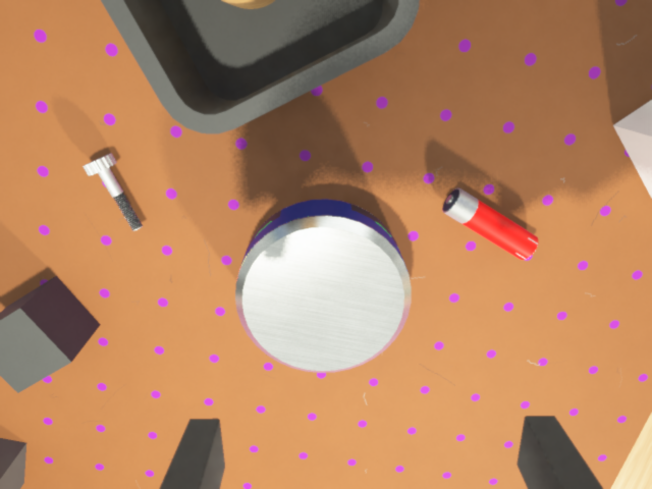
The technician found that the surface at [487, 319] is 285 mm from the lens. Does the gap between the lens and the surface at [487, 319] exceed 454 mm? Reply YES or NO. NO
